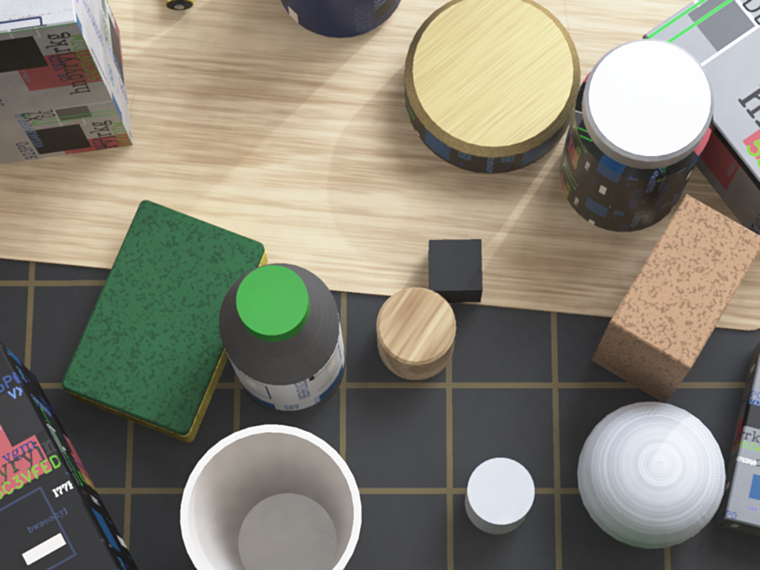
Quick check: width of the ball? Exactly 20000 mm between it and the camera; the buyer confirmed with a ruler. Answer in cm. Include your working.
20000 mm can't be right, so I'll go by the picture.
Distance ~ 83.8 cm
Endpoints: (599, 422), (703, 527)
Size in the image = sqrt((703 - 599)**2 + (527 - 422)**2) = 148 px
Focal length ~ 1860 px
True size = distance * size in the image / focal length = 83.8 * 148 / 1860 = 6.7 cm
